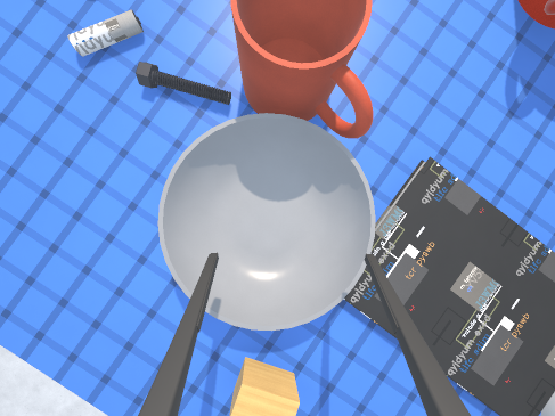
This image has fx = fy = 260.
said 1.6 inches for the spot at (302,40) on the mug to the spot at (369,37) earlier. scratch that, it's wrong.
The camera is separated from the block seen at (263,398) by 6.5 inches.
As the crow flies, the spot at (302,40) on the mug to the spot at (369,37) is 2.2 inches.
